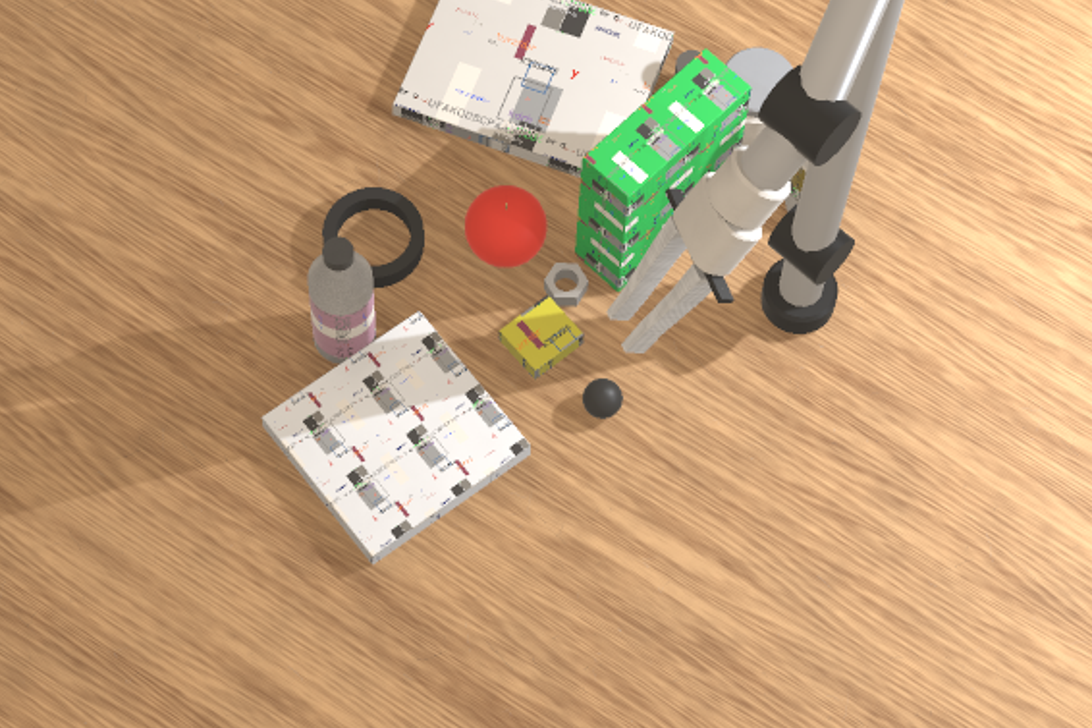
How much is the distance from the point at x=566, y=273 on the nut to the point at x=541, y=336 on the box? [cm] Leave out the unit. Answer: 8
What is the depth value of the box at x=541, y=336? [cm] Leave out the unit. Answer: 307
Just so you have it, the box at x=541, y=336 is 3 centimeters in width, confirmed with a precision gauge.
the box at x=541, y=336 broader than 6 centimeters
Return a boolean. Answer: False
